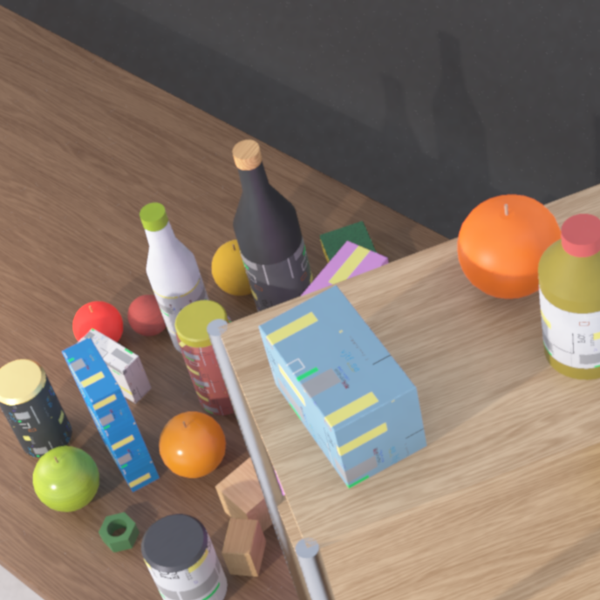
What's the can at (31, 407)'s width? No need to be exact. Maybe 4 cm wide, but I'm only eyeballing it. Close to 6 cm.
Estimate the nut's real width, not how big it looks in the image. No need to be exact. 5 cm or so.
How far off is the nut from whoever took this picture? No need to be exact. It's roughly 188 cm from the lens.
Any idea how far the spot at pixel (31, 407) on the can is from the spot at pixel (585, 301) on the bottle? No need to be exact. approx 89 cm
